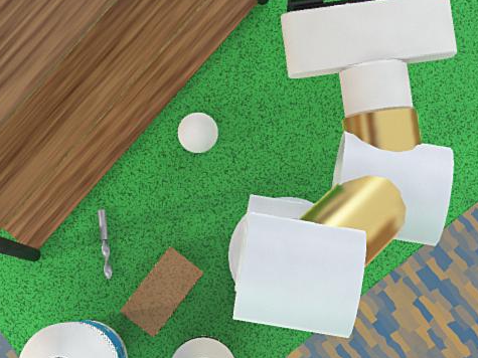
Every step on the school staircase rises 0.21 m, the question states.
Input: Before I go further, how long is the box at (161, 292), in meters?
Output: 0.09 m.
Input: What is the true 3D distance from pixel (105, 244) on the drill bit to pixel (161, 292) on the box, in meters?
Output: 0.08 m.
